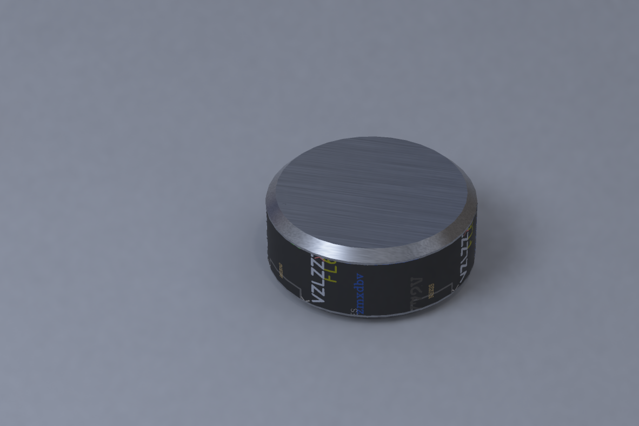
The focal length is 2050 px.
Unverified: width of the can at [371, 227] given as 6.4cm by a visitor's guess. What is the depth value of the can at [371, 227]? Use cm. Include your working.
Real size: about 8.3 cm
Opposite edges: (266, 227), (476, 227)
Apparent size = 476 - 266 = 210 px
Distance from the camera = focal length * real size / apparent size = 2050 * 8.3 / 210 = 81.0 cm
